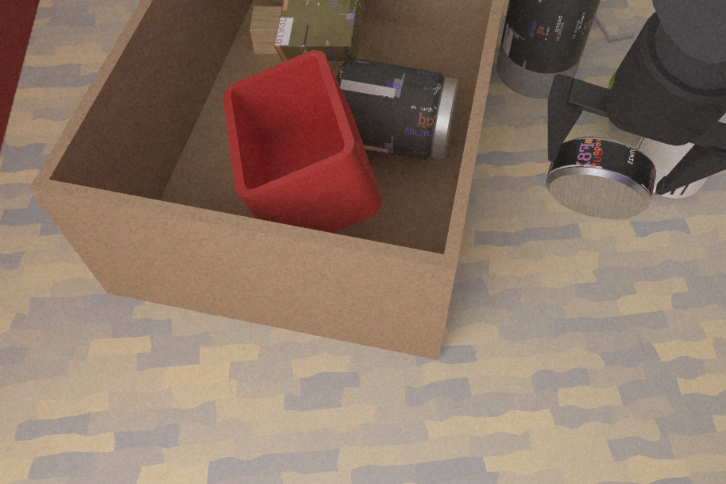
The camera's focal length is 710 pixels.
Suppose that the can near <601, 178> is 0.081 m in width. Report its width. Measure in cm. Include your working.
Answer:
True size = 8.1 cm, as given
Answer: 8.1 cm
